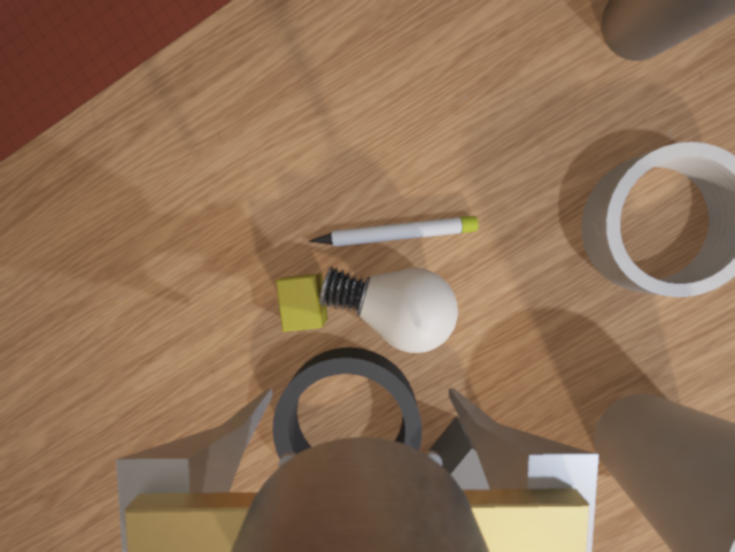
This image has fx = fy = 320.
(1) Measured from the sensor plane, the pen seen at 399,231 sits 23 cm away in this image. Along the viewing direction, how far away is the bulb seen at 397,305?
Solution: 19.3 cm
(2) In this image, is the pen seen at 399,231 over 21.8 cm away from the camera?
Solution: yes
